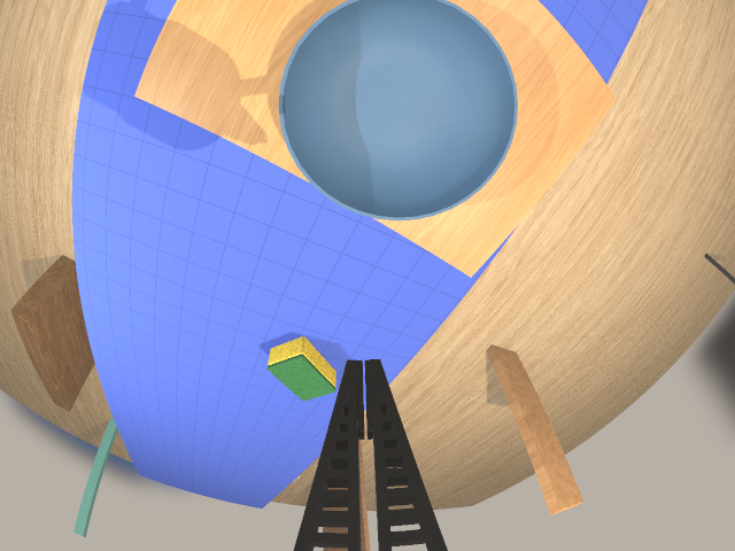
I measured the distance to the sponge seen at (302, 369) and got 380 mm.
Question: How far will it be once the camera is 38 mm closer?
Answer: 342 mm

